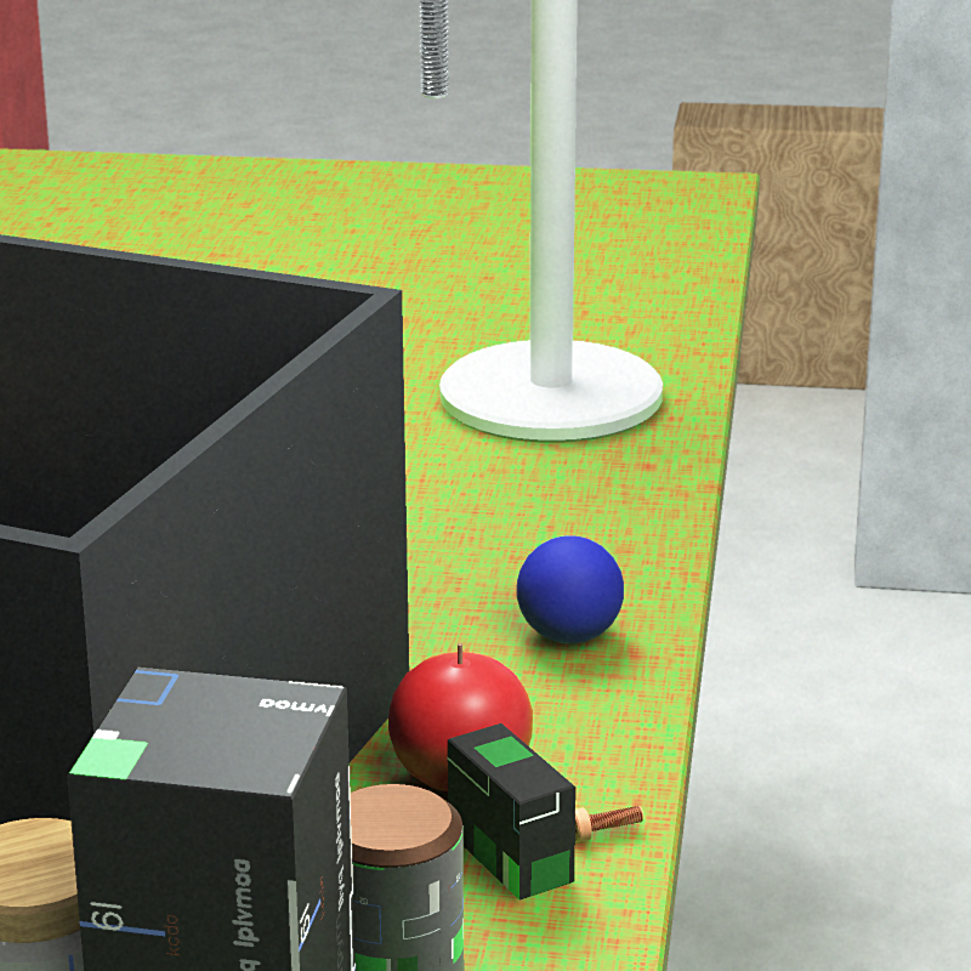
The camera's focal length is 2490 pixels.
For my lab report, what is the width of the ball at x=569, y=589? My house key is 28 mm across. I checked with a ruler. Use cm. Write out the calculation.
Distance ≈ 129.5 cm
Edge pixels: (517, 589), (623, 589)
Span in the image = 623 − 517 = 106 px
True span = distance × span in the image / focal length = 129.5 × 106 / 2490 = 5.5 cm
